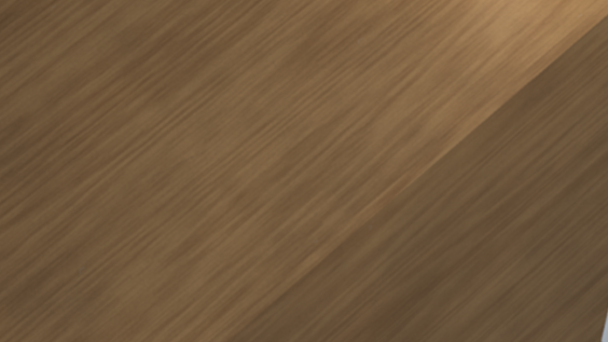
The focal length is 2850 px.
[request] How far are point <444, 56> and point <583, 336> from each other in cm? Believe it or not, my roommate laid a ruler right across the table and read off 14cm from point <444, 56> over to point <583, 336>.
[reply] 14cm
